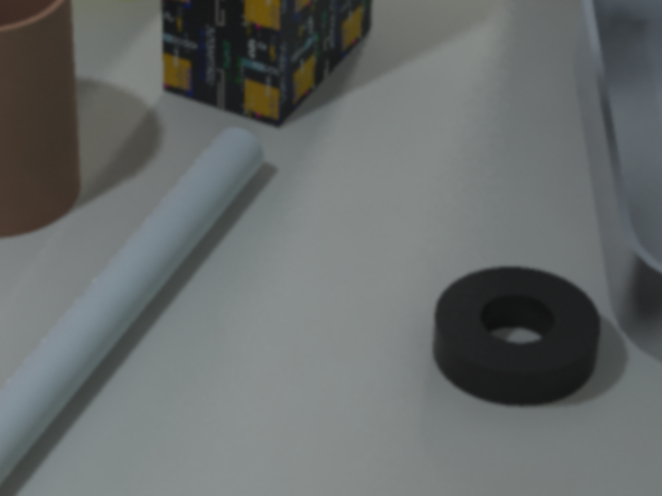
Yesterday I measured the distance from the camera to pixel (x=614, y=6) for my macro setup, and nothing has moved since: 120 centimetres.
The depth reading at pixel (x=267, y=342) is 101.5 centimetres.
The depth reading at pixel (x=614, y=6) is 120 centimetres.
